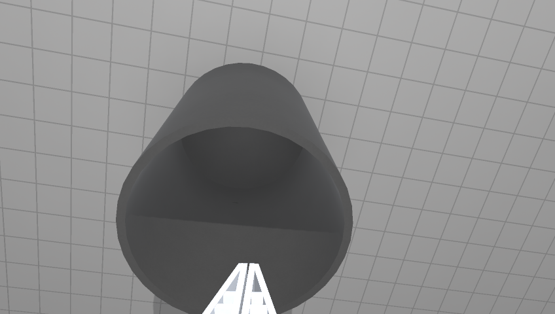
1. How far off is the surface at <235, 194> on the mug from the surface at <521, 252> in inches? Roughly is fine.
8
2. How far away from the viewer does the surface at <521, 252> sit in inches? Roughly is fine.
11
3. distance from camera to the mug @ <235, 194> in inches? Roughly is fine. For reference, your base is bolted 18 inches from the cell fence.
10
